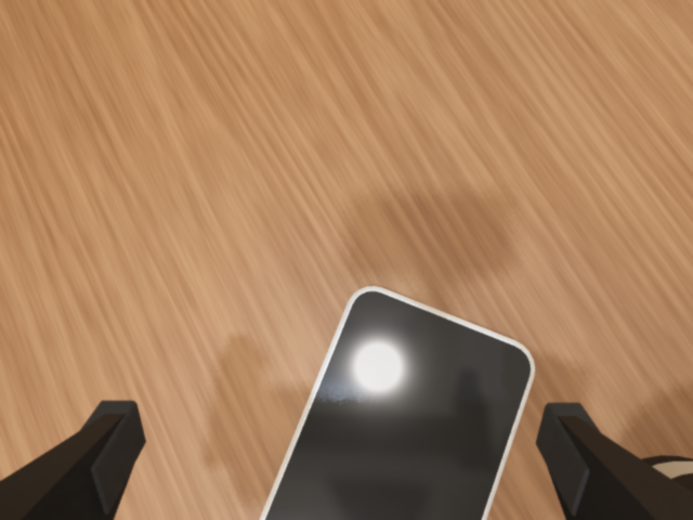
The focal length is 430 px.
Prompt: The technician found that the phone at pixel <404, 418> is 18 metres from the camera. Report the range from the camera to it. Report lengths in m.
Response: I think there's been a mix-up: it looks like 0.162 metres, not 18 metres.

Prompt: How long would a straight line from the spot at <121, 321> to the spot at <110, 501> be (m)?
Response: 0.106 metres.

